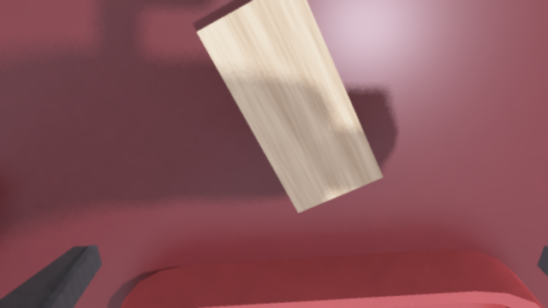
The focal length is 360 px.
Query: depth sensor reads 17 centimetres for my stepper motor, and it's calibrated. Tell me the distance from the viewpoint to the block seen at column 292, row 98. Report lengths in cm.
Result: 12.5 centimetres
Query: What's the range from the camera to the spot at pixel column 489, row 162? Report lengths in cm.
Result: 16 centimetres
